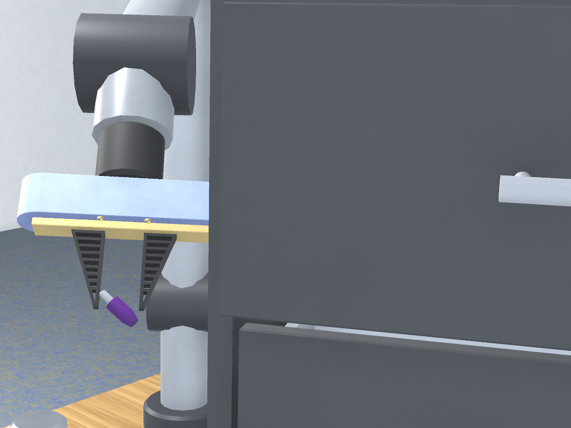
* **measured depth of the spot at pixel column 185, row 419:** 41 inches.
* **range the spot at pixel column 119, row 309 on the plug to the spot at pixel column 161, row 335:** 19.5 inches.
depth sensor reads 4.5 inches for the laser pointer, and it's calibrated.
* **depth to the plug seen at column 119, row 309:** 22.9 inches.
